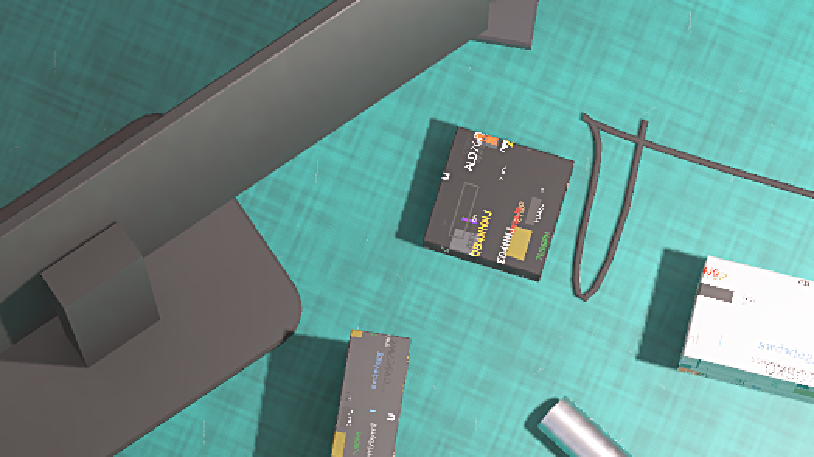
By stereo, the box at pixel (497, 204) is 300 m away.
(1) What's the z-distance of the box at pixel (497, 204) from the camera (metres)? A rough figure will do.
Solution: 300 m can't be right. It looks like about 3.6 m.
